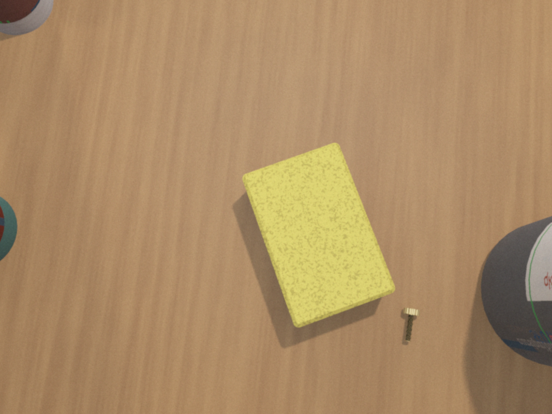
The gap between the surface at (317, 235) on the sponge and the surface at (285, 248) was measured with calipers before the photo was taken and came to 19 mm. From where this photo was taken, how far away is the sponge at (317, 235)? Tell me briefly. It's 290 mm away.
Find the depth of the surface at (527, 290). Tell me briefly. The depth is 248 mm.
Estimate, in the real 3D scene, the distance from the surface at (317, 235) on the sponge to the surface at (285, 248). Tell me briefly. I'll go with the given 19 mm.
